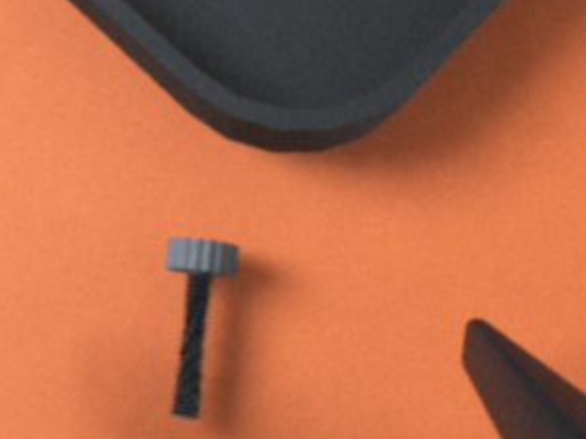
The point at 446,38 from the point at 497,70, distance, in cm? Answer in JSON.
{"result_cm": 2.6}

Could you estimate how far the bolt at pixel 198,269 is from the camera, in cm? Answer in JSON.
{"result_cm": 15.4}

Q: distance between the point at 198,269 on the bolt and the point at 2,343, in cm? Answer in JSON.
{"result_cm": 4.5}

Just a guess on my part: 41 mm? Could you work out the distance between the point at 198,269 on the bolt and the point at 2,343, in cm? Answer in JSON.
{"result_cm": 4.5}

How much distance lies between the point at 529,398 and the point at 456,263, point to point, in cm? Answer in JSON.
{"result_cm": 5.3}

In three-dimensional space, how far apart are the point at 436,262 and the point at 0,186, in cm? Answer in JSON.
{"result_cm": 9.3}

